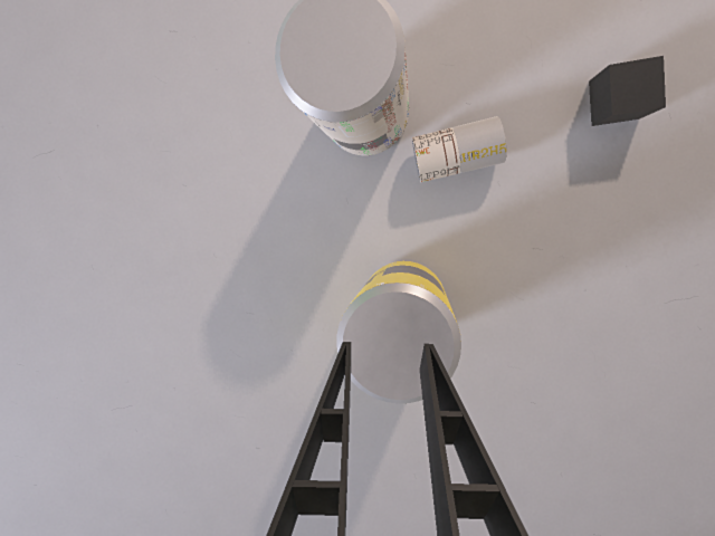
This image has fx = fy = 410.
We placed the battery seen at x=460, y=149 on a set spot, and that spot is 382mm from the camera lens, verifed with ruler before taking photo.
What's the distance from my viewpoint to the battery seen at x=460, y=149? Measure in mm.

382mm

